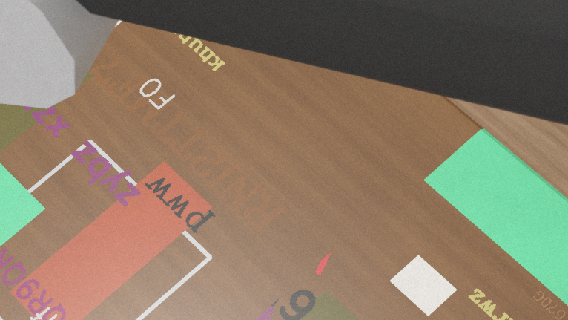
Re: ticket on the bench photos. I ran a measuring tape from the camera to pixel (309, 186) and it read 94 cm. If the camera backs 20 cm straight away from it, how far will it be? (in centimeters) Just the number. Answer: 114
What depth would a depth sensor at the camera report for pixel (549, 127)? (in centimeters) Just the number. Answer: 194.1
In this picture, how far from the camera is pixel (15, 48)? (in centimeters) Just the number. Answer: 49.6
